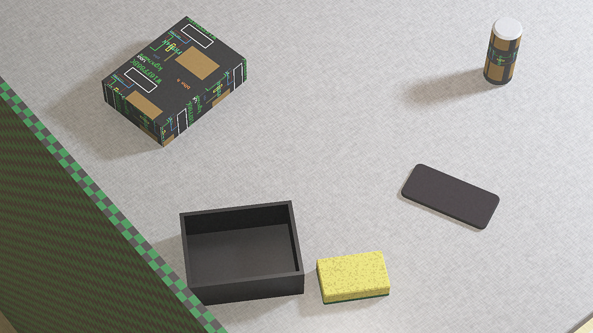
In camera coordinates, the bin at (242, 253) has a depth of 2.22 m.
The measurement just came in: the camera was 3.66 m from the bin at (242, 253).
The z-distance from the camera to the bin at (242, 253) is 3.66 m.
